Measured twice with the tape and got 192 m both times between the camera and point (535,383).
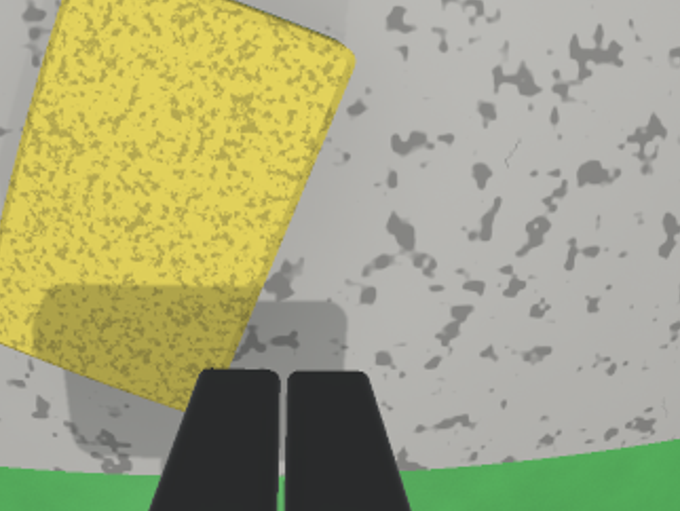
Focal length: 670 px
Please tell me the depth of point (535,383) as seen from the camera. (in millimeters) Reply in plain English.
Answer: Roughly 192 mm. The 192 m figure must have the wrong number or unit.
